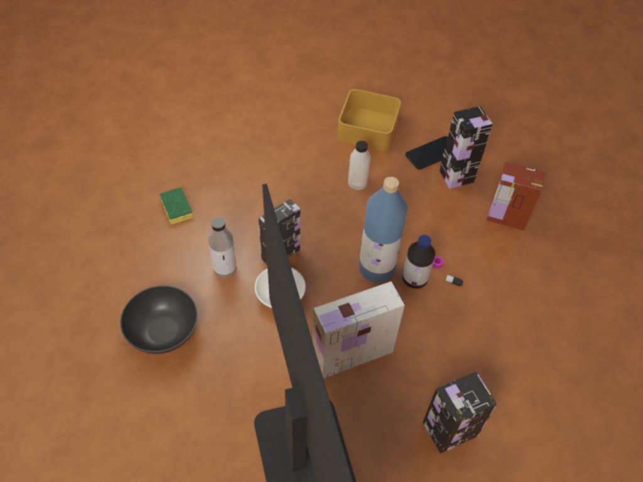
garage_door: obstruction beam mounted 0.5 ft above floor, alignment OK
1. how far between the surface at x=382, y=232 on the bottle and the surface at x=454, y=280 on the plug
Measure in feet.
0.9 ft
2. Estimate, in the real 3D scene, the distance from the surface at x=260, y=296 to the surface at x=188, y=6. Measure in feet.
3.8 ft
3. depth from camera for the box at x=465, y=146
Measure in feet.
5.5 ft
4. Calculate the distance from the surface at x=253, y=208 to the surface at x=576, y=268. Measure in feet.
2.7 ft
